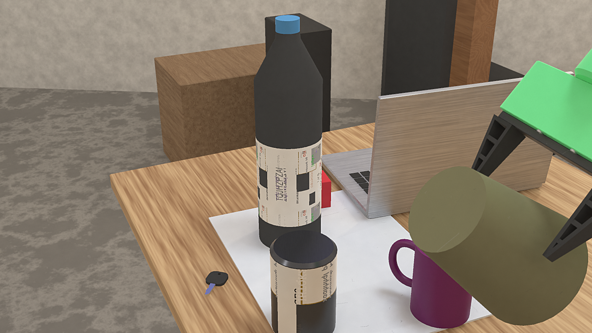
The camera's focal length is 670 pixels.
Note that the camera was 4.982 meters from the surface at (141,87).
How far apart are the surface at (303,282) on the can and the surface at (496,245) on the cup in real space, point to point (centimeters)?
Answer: 39 centimeters.
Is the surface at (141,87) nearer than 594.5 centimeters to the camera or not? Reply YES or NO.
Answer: YES.
